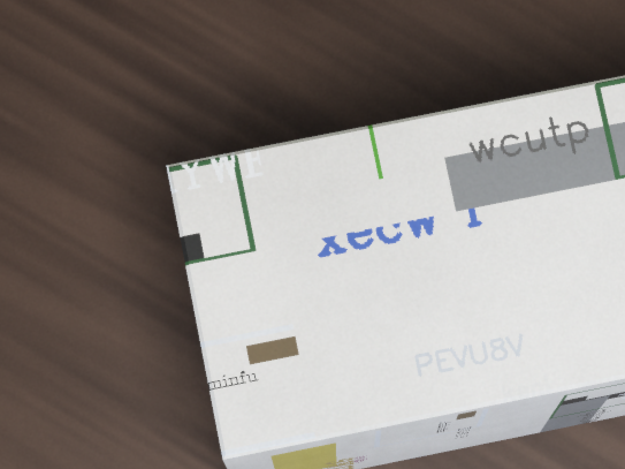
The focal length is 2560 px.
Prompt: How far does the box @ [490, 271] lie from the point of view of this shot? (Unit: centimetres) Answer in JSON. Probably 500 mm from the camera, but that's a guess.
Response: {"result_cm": 50.4}

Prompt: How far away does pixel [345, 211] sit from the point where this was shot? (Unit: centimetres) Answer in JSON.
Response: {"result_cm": 50.7}

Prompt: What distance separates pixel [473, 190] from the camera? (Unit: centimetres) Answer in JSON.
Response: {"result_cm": 50.7}

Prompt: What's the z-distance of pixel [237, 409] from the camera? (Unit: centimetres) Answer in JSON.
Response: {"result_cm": 50}

